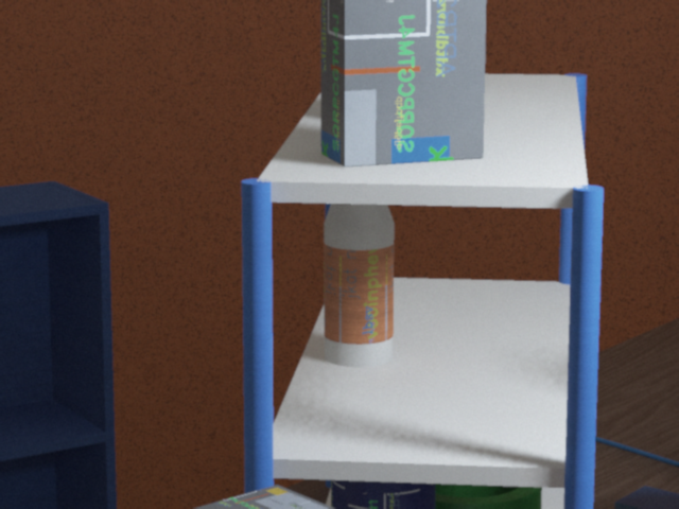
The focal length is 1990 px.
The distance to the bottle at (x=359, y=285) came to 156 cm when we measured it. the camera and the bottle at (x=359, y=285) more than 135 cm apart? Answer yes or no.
yes
